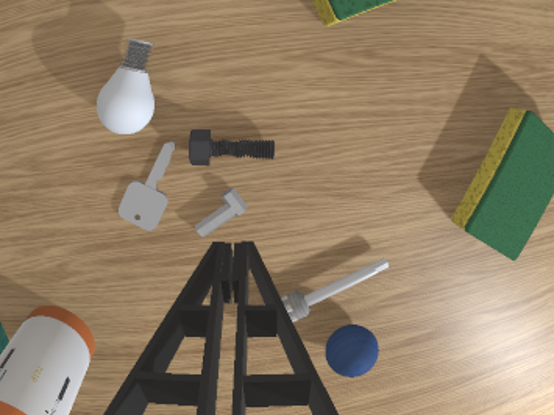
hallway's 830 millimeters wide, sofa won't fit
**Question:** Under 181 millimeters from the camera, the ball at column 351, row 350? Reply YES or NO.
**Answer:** NO.

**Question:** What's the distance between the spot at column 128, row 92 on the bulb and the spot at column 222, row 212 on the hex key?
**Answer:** 92 millimeters.

